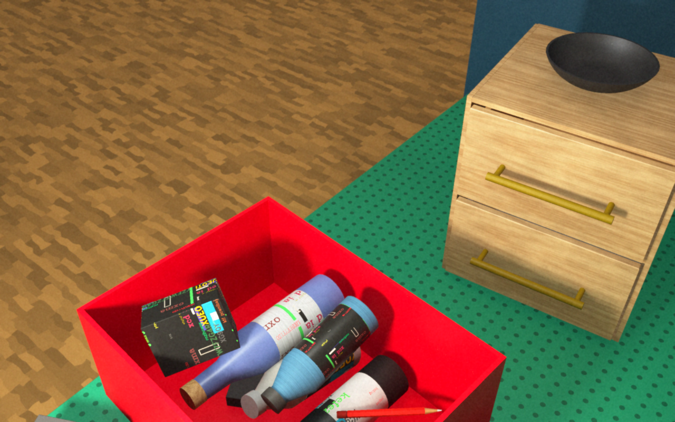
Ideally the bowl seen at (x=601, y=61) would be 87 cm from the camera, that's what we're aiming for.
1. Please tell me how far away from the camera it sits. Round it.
Around 98 cm.
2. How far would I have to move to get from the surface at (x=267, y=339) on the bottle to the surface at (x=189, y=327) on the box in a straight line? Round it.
Around 10 cm, point to point.
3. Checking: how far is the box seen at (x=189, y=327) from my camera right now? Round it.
Estimated at 79 cm.
